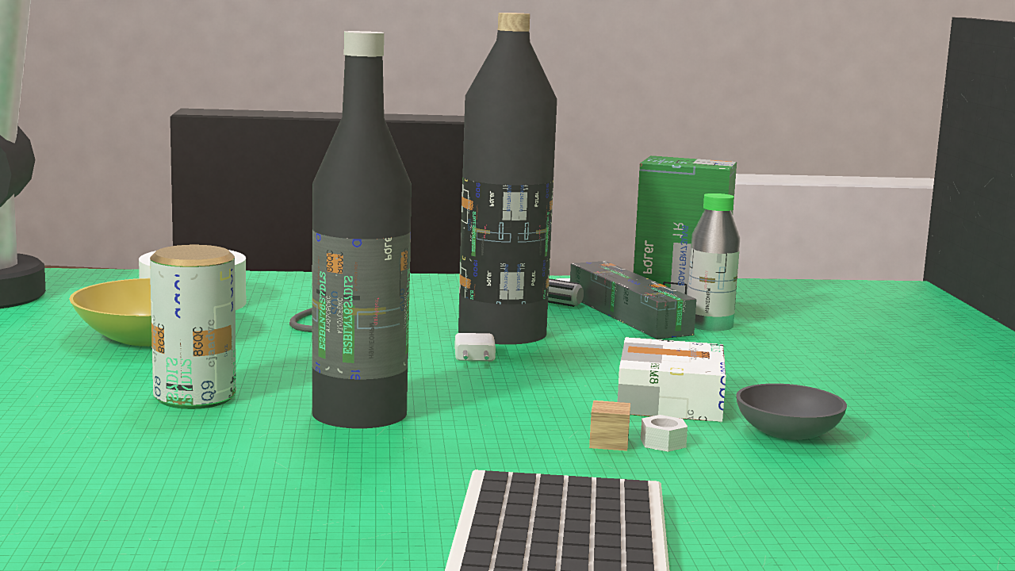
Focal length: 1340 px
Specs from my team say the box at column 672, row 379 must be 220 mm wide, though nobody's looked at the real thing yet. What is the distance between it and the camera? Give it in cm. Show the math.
Physical size ≈ 8.5 cm
Opposite edges: (618, 375), (724, 383)
Size in the image = sqrt((724 - 618)^2 + (383 - 375)^2) = 106 px
Distance = focal length * physical size / size in the image = 1340 * 8.5 / 106 = 107.5 cm
